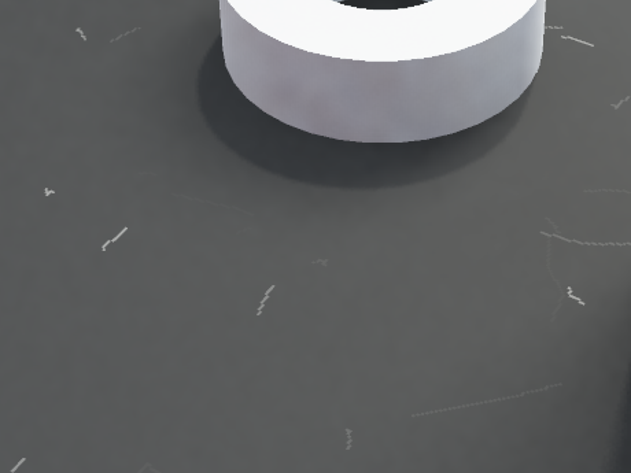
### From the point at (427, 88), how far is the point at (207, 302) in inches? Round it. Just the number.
2

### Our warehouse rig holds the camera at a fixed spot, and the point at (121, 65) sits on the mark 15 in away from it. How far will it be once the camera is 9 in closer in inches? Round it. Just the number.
6

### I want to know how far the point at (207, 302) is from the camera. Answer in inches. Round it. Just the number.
13

